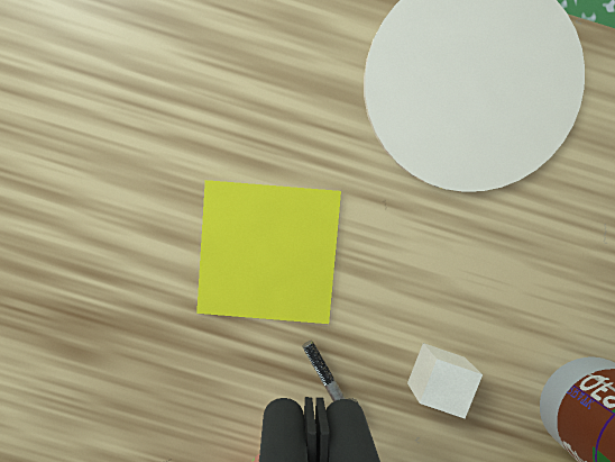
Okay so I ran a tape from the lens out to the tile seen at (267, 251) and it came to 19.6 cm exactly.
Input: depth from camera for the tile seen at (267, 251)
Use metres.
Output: 0.196 metres
